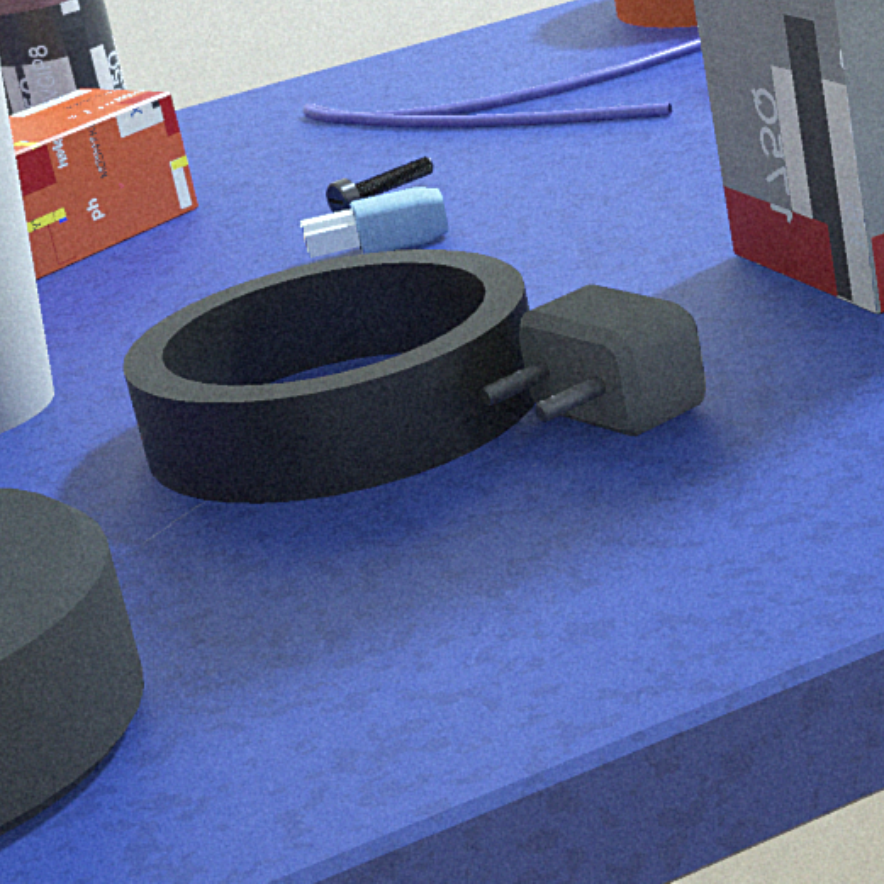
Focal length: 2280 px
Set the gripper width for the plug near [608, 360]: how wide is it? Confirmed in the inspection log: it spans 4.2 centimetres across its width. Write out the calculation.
True size: about 4.2 cm (given)
So the width is 4.2 cm.
